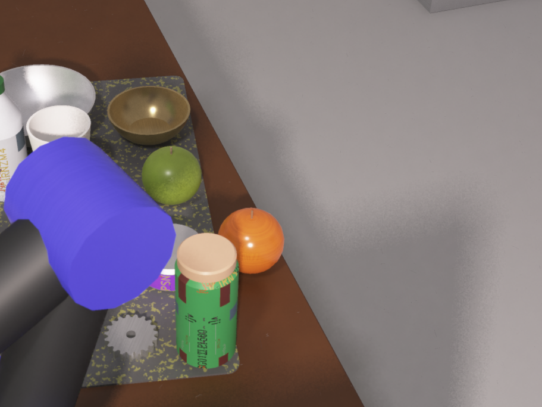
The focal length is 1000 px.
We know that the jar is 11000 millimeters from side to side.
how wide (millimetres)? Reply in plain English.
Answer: It looks closer to 63 millimeters, so I'd double-check that 11000 millimeters.
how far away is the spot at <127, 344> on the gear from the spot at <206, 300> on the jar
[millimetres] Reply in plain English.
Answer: It's about 134 millimeters.
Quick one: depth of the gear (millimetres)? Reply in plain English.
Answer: It's roughly 1076 millimeters from the lens.
